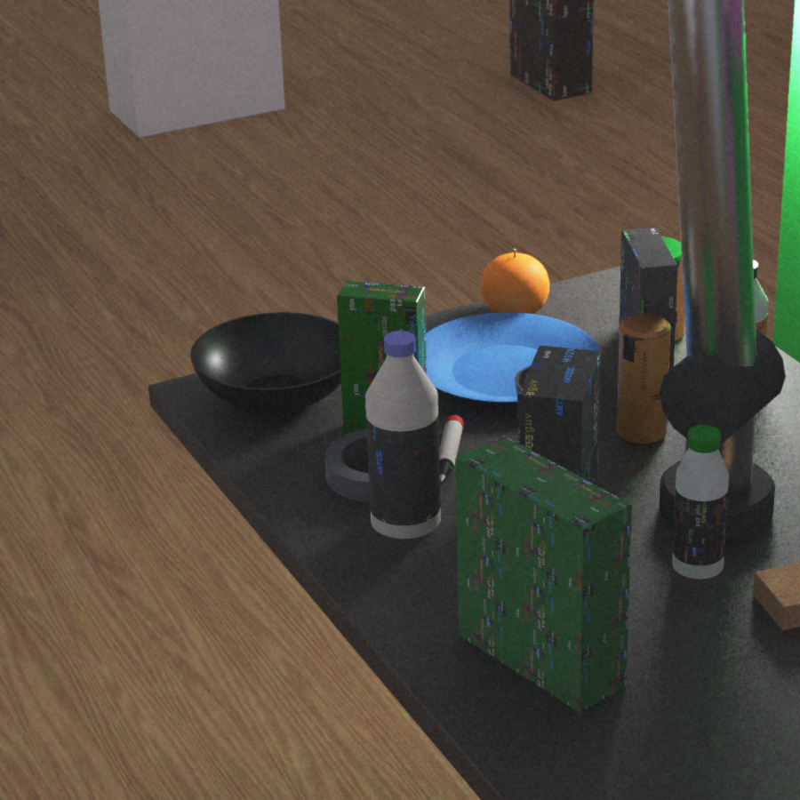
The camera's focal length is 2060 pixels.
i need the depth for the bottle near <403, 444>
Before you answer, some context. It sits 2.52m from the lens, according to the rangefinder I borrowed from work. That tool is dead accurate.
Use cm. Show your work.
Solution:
Depth = 252.0 cm (as stated)
So the depth is 252.0 cm.
